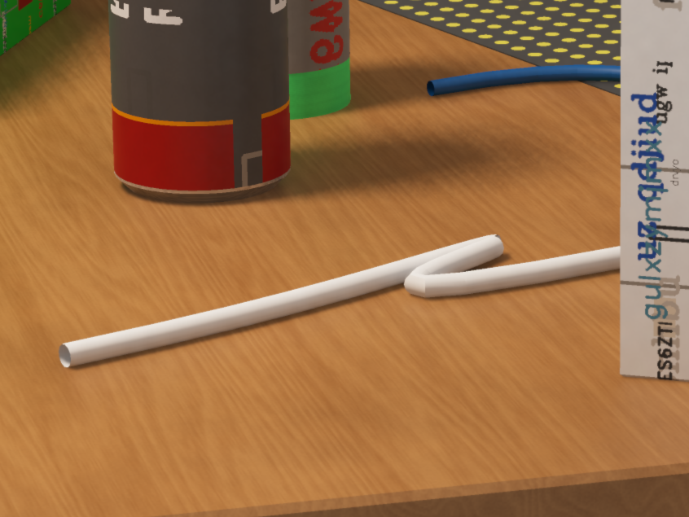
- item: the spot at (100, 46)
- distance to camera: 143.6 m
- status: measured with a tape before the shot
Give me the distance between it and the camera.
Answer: I think there's been a mix-up: it looks like 143.6 cm, not 143.6 m.
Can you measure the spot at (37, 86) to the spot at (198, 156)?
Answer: I get 15.8 cm.
